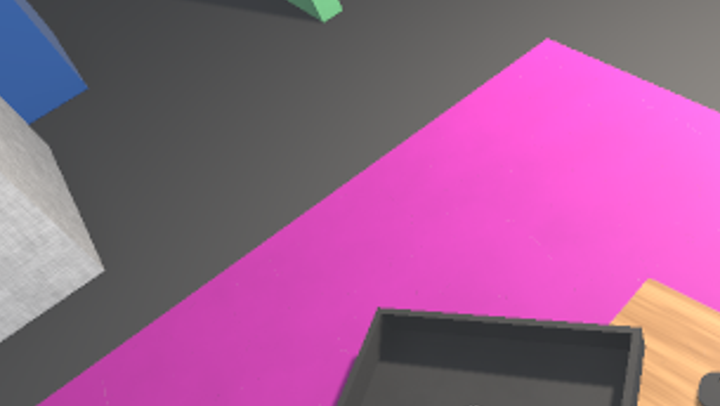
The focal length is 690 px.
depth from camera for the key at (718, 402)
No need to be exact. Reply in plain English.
The key at (718, 402) sits about 16 inches away.

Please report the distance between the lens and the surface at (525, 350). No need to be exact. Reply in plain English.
Its depth is about 20 inches.

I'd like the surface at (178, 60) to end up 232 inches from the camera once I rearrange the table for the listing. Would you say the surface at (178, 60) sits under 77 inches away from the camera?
No.

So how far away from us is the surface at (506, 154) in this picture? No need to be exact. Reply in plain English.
Close to 26 inches.

